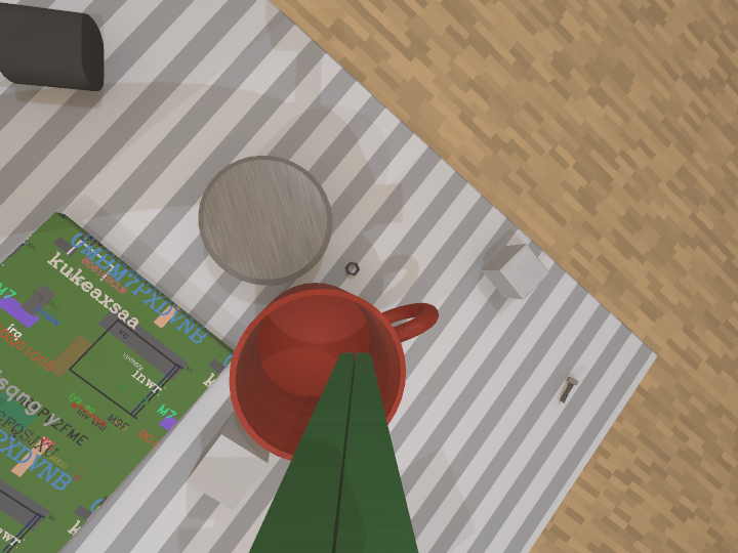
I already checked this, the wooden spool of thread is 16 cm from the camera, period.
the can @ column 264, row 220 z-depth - 23 cm.
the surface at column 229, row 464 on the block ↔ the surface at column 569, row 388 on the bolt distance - 28 cm.
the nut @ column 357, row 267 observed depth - 27 cm.
